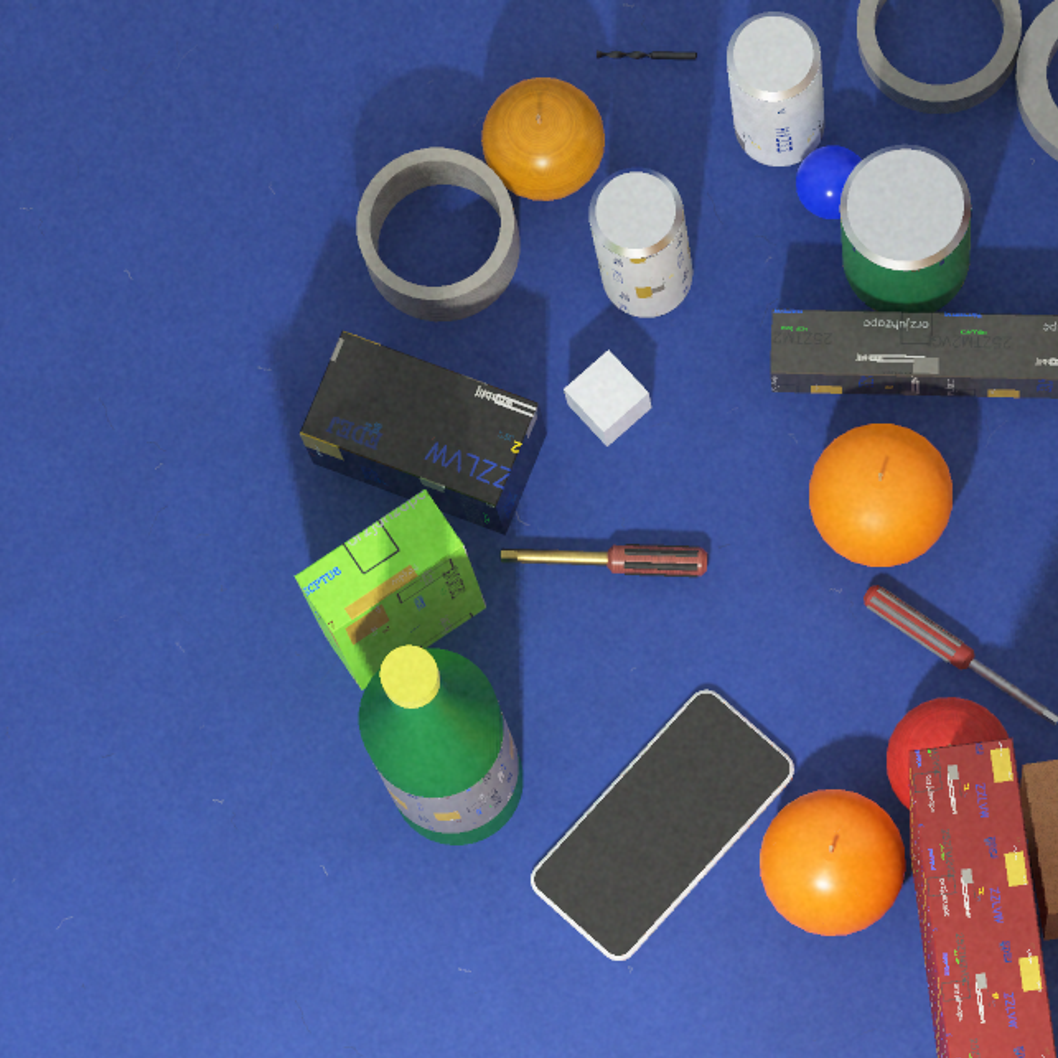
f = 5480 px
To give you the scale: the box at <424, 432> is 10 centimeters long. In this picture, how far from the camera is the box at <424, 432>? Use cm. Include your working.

Actual span ≈ 10.0 cm (from the question)
Endpoints: (316, 392), (529, 472)
Span in the image = √((529 - 316)² + (472 - 392)²) = 228 px
Distance from the camera = focal length × actual span / span in the image = 5480 × 10.0 / 228 = 240.4 cm
